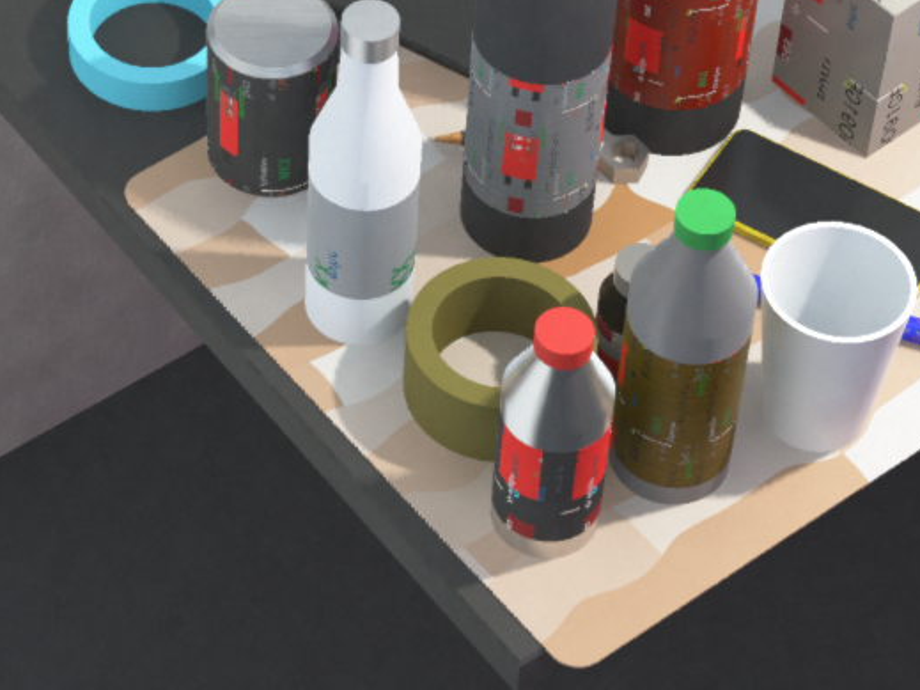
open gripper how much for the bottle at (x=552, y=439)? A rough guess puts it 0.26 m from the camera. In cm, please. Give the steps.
Depth ≈ 182.5 cm
Endpoints: (498, 426), (608, 438)
Apparent size = sqrt((608 - 498)^2 + (438 - 426)^2) = 111 px
Focal length ≈ 3580 px
True size = depth * apparent size / focal length = 182.5 * 111 / 3580 = 5.7 cm
